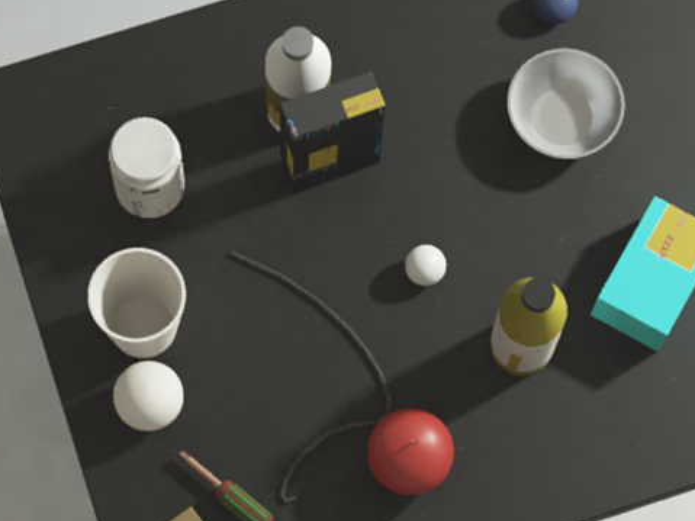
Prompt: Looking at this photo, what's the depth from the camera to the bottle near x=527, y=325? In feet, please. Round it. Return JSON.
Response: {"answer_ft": 8}

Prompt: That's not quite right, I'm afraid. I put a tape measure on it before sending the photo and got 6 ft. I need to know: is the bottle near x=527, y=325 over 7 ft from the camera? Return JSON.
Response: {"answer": false}

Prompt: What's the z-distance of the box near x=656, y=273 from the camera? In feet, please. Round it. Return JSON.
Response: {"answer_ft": 6}

